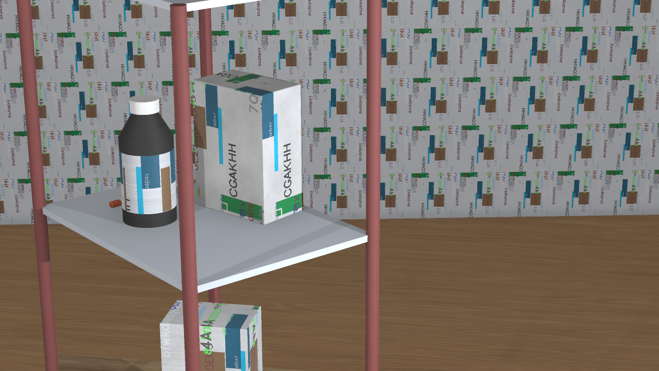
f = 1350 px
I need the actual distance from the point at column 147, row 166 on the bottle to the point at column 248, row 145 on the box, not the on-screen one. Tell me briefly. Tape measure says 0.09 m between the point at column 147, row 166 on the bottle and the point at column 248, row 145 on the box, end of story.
0.09 m

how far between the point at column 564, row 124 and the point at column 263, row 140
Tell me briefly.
2.6 m

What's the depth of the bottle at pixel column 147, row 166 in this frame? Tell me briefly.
That's 1.17 m.

